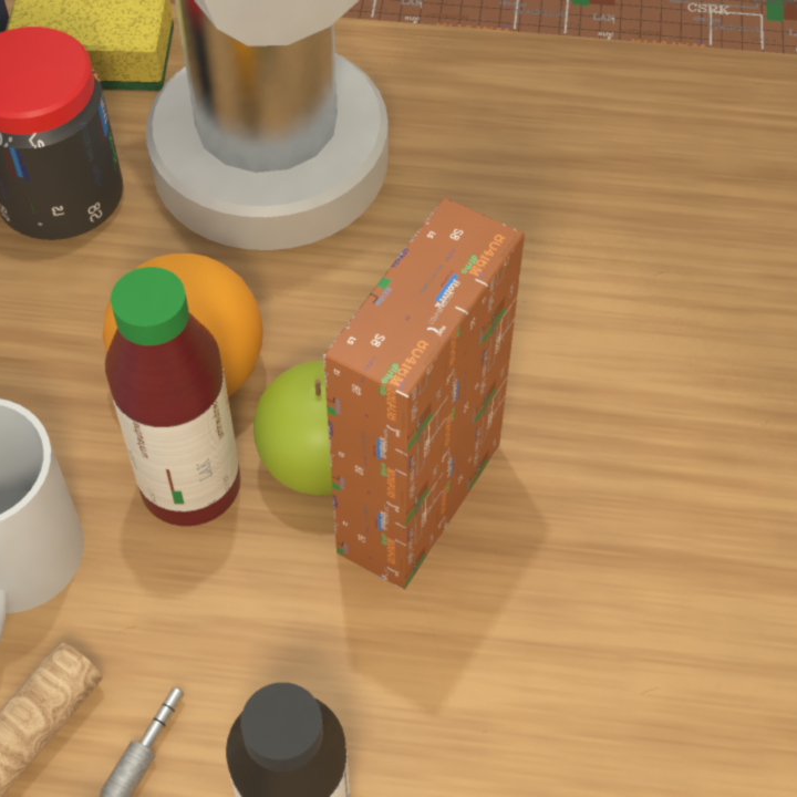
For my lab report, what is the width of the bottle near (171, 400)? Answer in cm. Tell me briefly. Looks like 4.7 centimeters.
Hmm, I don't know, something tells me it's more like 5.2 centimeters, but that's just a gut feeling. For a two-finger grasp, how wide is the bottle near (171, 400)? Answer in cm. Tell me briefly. I'd say 4.7 centimeters.
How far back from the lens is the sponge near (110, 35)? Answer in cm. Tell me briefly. The depth is 83.2 centimeters.
